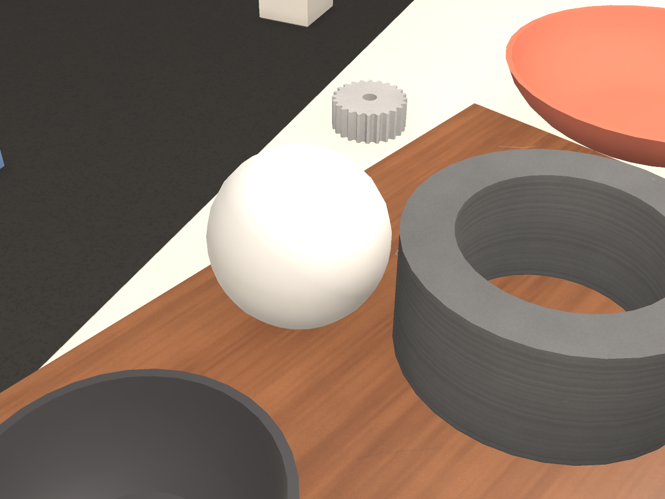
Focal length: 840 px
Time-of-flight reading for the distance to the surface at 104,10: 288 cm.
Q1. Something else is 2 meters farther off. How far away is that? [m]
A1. 4.88 meters

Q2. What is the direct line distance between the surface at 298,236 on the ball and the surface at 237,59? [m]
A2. about 2.4 meters

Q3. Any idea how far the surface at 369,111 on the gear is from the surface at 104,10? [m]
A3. about 2.686 meters

